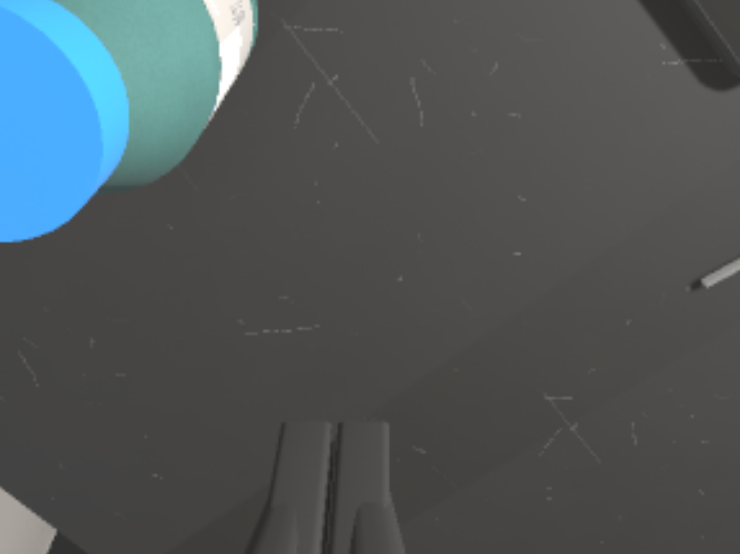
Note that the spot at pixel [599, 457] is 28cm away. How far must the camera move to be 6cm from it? 22cm
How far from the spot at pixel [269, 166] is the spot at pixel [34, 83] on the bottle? About 13.7cm
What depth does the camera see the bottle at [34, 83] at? About 8.5cm
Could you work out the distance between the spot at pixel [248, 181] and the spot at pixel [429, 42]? About 6.9cm
